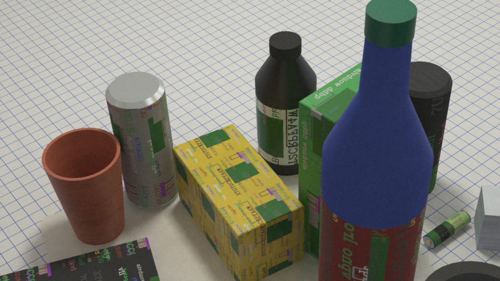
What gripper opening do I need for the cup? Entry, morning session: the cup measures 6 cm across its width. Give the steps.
Real span ≈ 6.0 cm, as given
So the width is 6.0 cm.
